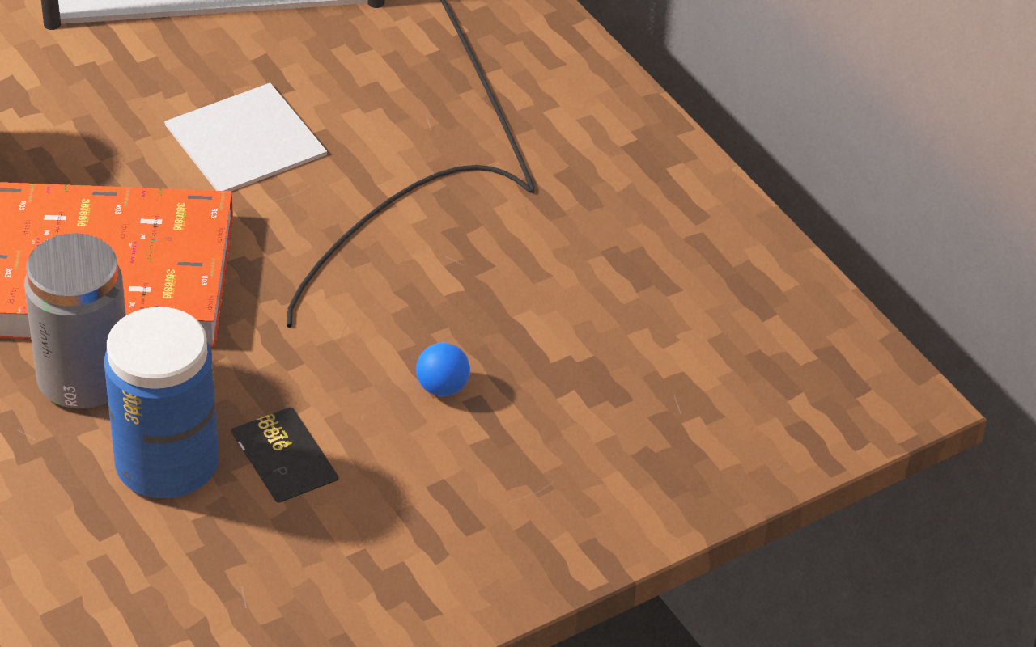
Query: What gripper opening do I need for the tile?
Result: Around 0.1 m.
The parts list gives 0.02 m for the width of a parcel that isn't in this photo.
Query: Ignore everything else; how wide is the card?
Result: Around 0.05 m.
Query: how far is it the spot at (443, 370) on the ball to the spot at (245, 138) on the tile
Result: Around 0.35 m.
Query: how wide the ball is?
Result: Around 0.04 m.
